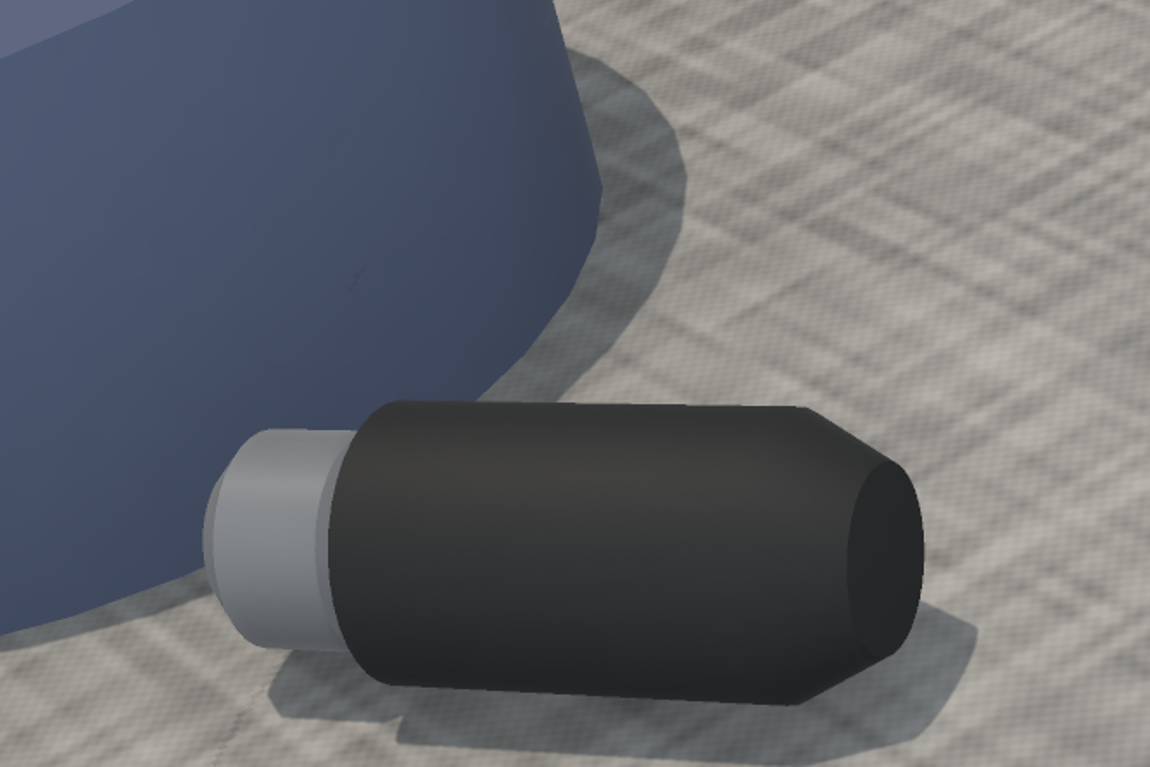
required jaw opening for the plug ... 0.021 m
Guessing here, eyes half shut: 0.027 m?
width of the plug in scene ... 0.021 m
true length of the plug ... 0.055 m
